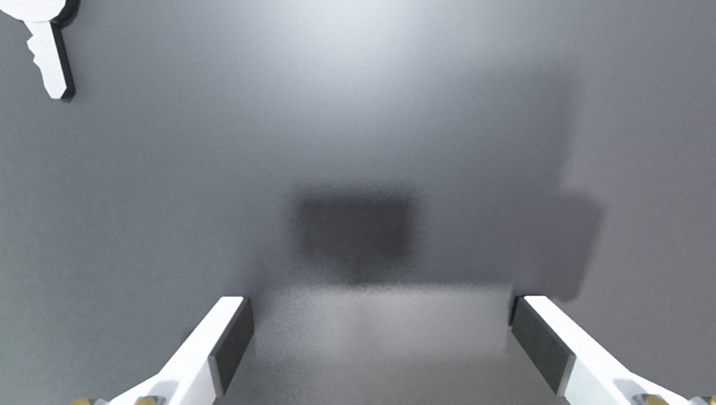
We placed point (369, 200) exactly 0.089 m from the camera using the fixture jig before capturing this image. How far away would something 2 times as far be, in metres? Going by the figure you gave, it's 0.178 m.
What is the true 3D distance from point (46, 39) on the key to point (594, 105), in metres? Going straight from point (46, 39) on the key to point (594, 105) covers 0.155 m.
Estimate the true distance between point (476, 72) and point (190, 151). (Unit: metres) Measured point to point, point (476, 72) and point (190, 151) are 0.09 m apart.
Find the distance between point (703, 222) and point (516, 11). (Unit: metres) As the crow flies, point (703, 222) to point (516, 11) is 0.101 m.
